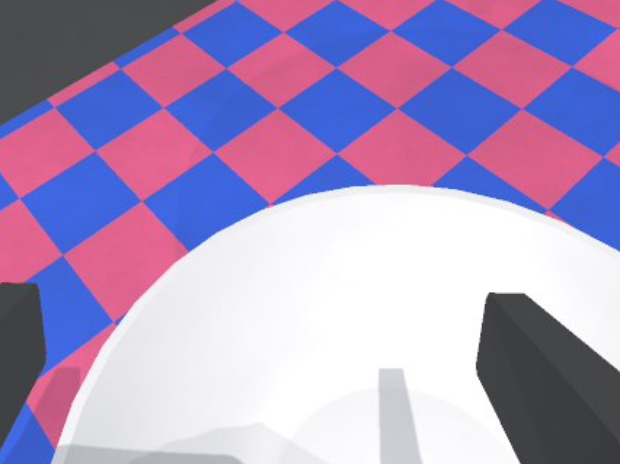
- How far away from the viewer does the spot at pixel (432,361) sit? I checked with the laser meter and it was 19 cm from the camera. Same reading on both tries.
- 19 cm
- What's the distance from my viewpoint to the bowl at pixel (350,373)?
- roughly 18.8 cm
